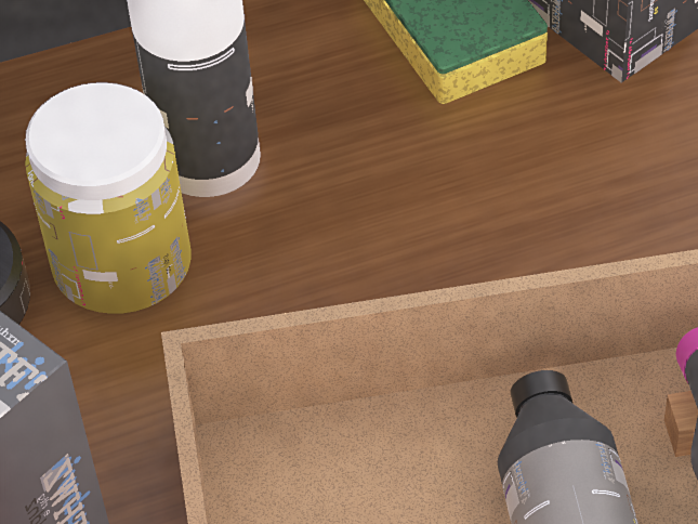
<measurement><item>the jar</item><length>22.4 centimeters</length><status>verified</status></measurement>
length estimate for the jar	22.4 centimeters
